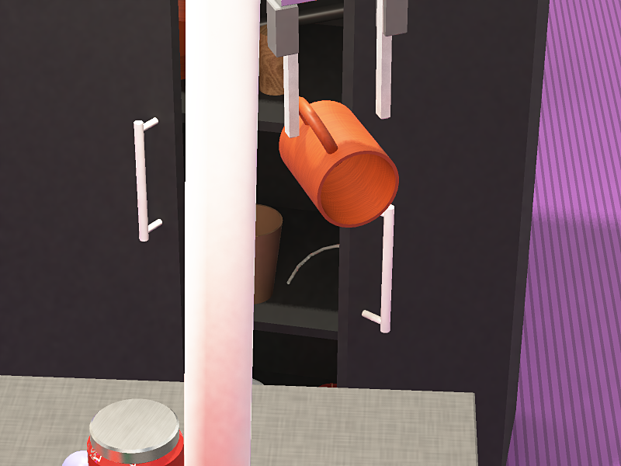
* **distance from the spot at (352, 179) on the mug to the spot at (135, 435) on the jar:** 0.9 feet
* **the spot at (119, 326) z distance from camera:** 7.4 feet
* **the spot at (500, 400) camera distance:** 7.6 feet
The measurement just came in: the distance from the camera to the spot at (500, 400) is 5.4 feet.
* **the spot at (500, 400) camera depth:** 5.4 feet
